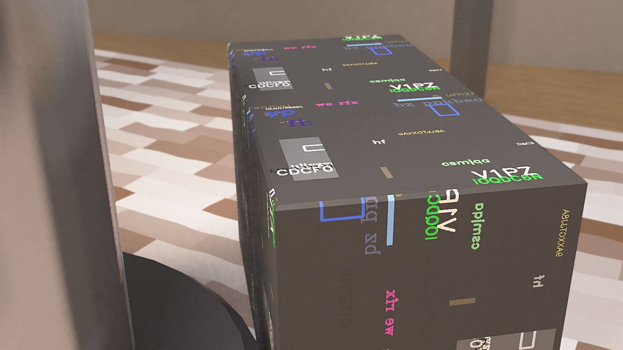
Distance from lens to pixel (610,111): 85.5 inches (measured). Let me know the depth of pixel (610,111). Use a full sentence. Relative to the camera, pixel (610,111) sits at a depth of 85.5 inches.
